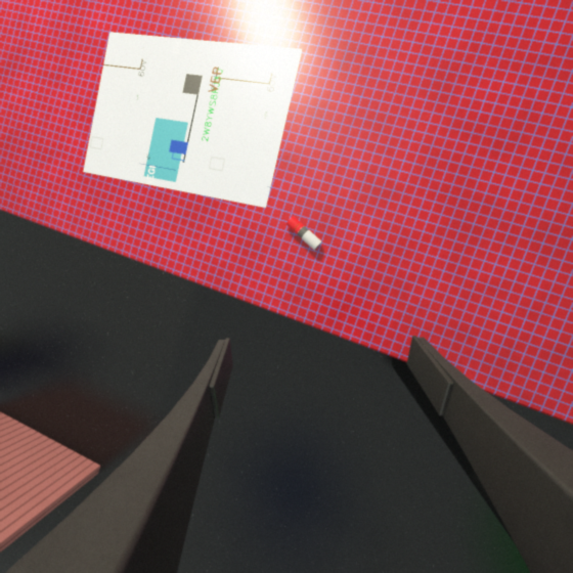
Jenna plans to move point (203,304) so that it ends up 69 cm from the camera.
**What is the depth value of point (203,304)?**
121.6 cm

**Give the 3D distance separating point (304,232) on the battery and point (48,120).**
45 cm

